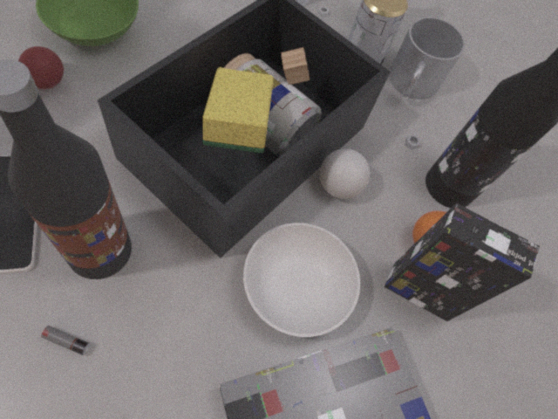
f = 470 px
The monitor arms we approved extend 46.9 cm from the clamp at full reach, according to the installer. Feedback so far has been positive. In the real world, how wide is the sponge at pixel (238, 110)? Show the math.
Distance ≈ 51.2 cm
Opposite edges: (206, 105), (268, 114)
Size in pixels = √((268 − 206)² + (114 − 105)²) = 63 px
Physical size = distance × size in pixels ÷ focal length = 51.2 × 63 ÷ 470 = 6.9 cm
